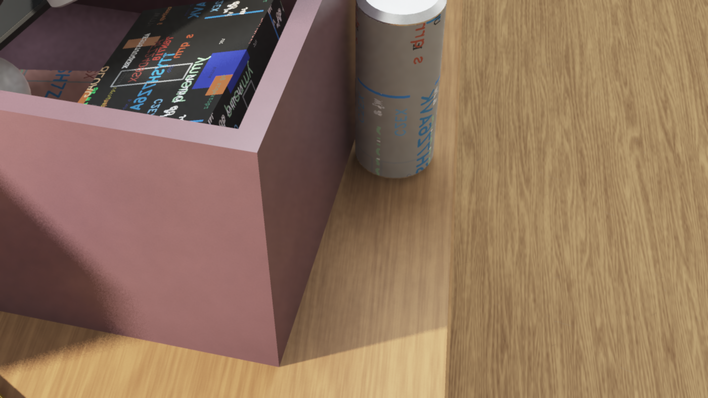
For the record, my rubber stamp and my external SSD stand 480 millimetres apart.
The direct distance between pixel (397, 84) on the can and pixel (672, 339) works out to 1015 millimetres.
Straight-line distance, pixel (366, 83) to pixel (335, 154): 50 millimetres.
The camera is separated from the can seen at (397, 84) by 571 millimetres.
